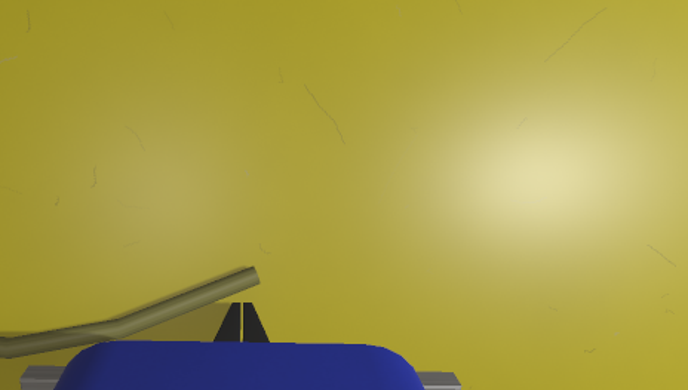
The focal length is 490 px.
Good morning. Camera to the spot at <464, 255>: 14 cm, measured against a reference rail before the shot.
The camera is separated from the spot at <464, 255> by 14 cm.
